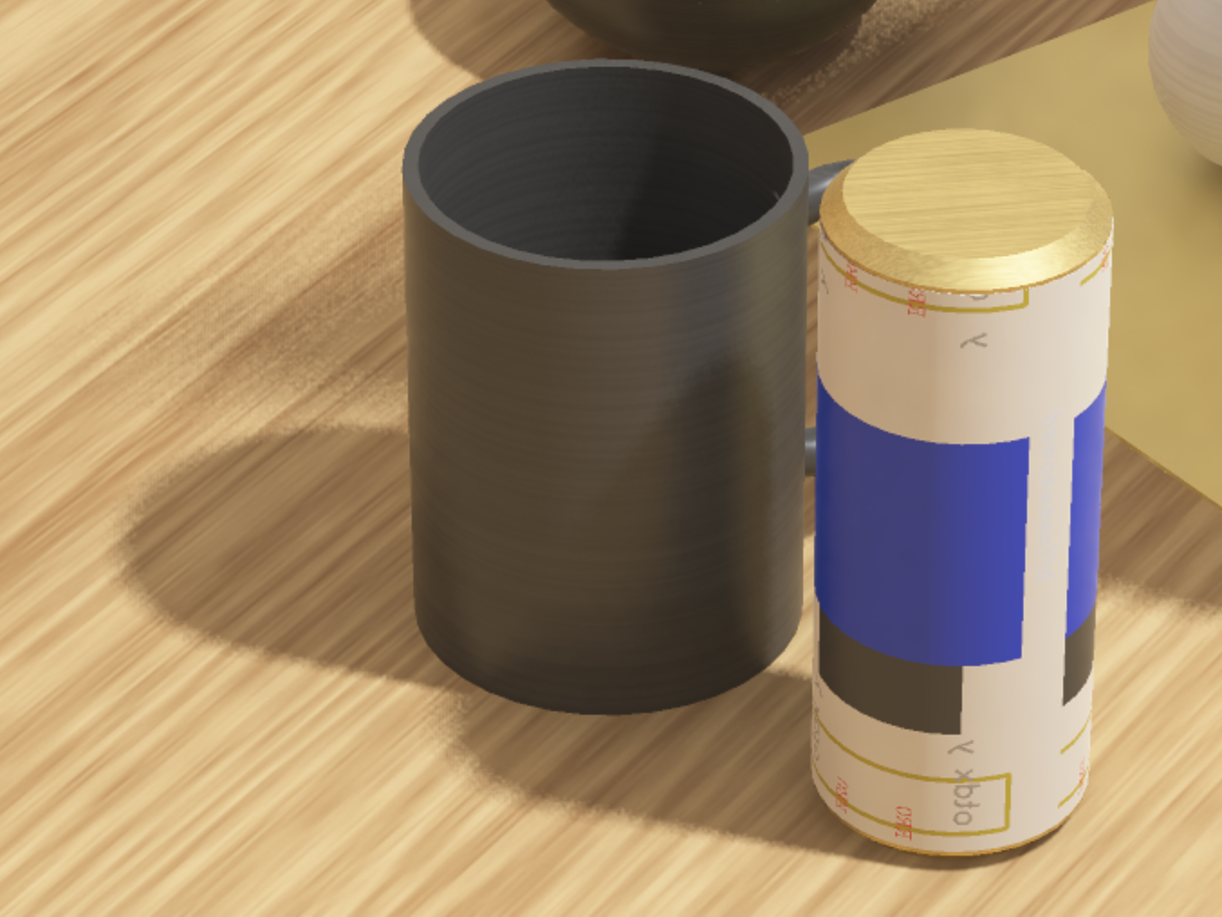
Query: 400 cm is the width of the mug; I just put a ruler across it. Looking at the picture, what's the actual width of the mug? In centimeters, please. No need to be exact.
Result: 400 cm can't be right. It looks like about 8 cm.
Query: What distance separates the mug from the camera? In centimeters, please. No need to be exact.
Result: 118 cm
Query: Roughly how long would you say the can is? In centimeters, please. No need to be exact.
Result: 14 cm
